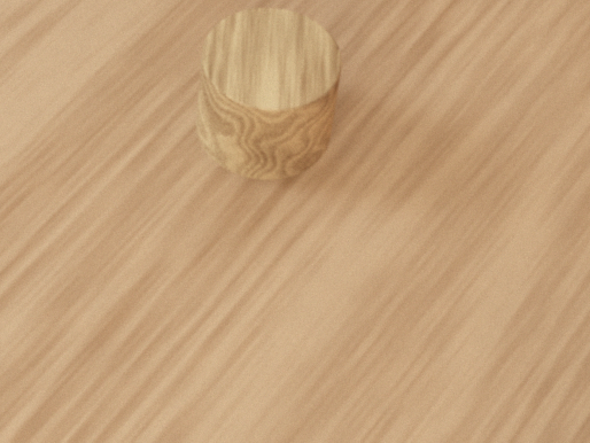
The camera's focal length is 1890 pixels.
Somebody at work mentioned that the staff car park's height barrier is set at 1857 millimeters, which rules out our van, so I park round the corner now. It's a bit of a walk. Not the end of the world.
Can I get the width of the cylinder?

roughly 36 millimeters

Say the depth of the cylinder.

Approximately 485 millimeters.

